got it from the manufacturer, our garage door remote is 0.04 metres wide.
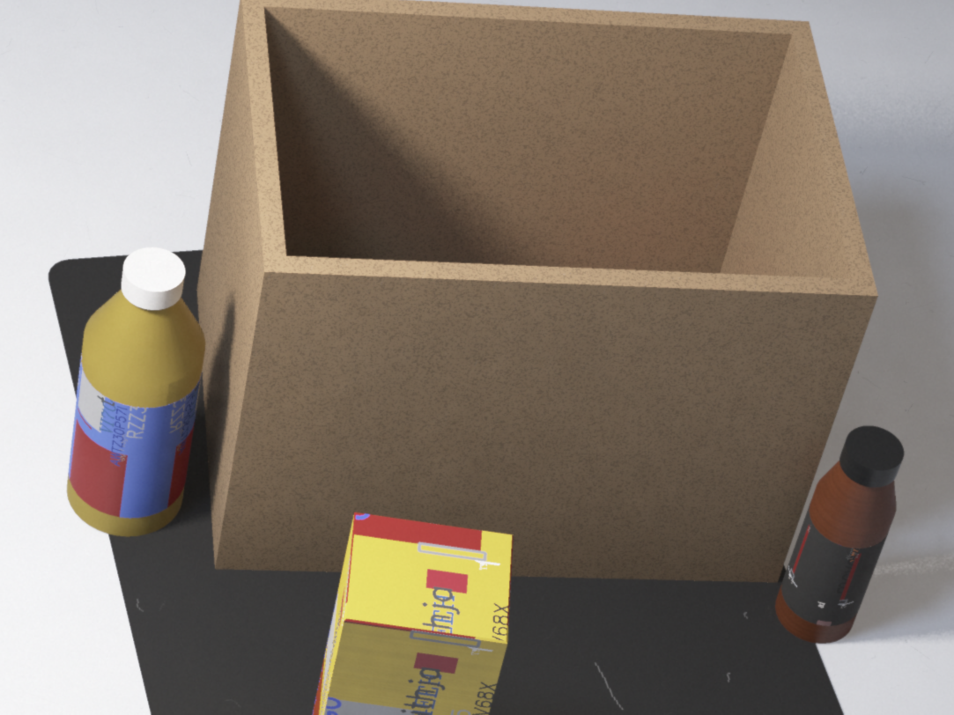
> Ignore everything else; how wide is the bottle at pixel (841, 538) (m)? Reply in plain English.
0.04 metres, roughly.
